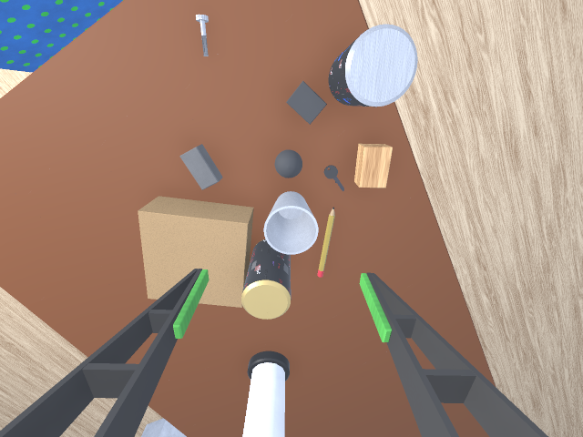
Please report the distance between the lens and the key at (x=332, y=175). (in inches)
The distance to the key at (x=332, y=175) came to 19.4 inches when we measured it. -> 19.4 inches.
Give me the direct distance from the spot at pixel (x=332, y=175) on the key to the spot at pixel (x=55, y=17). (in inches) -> Roughly 39.1 inches.
